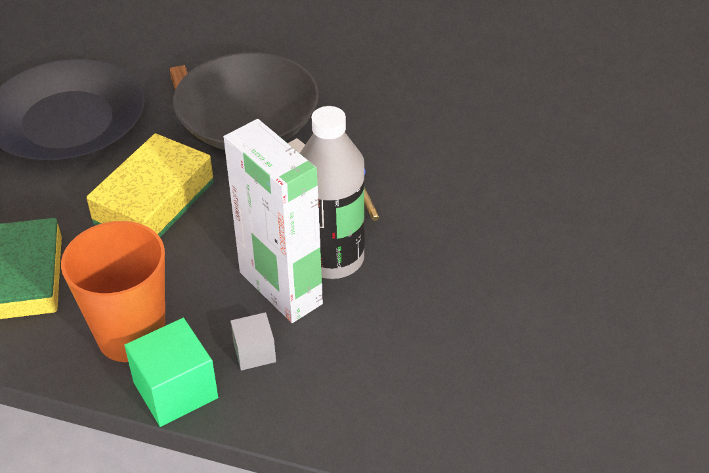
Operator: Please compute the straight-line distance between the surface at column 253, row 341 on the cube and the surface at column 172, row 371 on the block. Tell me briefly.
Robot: Somewhere around 83 millimeters.
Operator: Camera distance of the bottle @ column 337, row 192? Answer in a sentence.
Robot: The camera is 988 millimeters from the bottle @ column 337, row 192.
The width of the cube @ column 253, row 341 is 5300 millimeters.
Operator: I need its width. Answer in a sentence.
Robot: I think there's been a mix-up: it looks like 34 millimeters, not 5300 millimeters.
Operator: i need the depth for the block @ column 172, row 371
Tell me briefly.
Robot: 915 millimeters.
